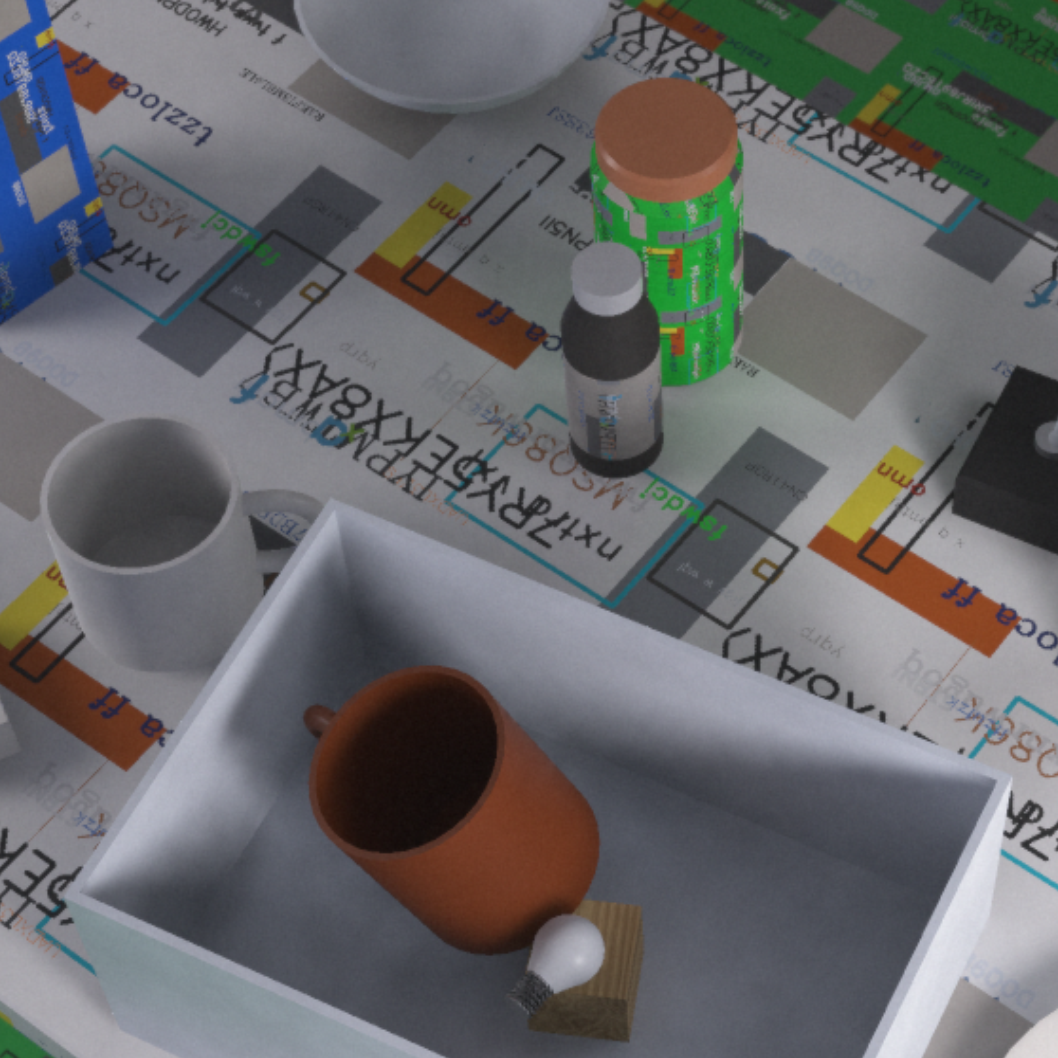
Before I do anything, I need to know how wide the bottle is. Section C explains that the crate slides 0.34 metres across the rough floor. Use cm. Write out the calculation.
Distance from the camera ≈ 127.2 cm
Opposite edges: (564, 362), (659, 358)
Size in the image = √((659 − 564)² + (362 − 358)²) = 95 px
Focal length ≈ 2920 px
Actual size = distance from the camera × size in the image / focal length = 127.2 × 95 / 2920 = 4.1 cm
